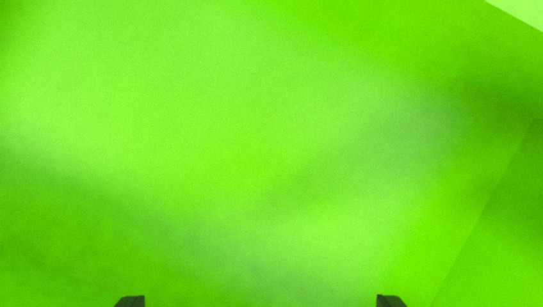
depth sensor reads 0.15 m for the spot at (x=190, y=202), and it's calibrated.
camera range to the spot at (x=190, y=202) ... 0.15 m
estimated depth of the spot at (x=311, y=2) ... 0.143 m
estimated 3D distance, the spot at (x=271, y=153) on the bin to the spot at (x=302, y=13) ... 0.055 m
